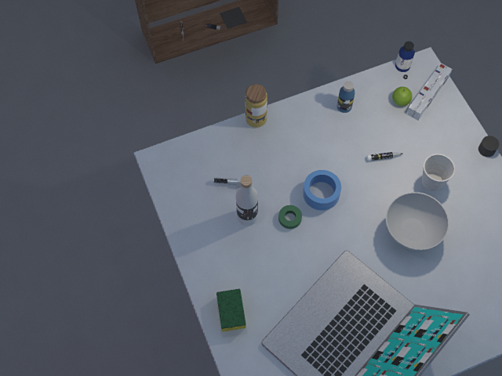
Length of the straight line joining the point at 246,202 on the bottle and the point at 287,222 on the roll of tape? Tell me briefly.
Close to 0.17 m.

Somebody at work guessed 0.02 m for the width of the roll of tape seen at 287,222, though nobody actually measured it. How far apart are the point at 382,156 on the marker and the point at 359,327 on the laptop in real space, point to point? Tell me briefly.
0.52 m

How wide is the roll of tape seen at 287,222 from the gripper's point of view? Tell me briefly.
About 0.06 m.

